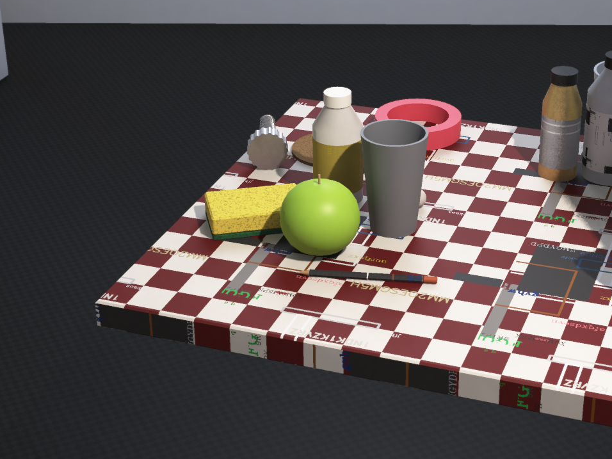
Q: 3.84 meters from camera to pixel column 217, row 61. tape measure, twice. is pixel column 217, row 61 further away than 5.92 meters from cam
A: nope
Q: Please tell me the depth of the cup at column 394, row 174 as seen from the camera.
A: 1.41 meters
